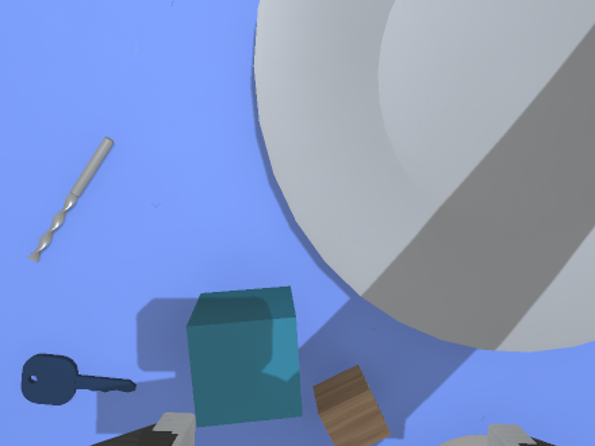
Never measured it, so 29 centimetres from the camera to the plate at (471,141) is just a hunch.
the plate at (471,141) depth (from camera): 22 centimetres
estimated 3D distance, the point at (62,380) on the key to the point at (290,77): 17 centimetres
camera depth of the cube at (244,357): 19 centimetres
